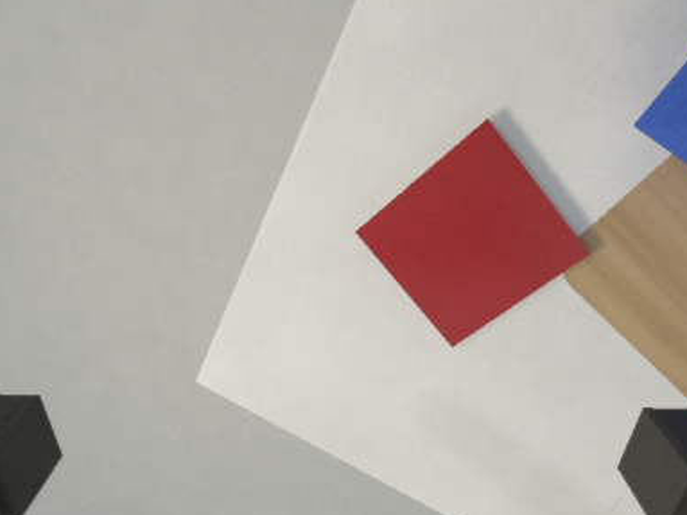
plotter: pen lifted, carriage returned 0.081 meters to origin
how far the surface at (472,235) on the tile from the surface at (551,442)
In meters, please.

0.09

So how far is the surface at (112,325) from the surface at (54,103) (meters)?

0.43

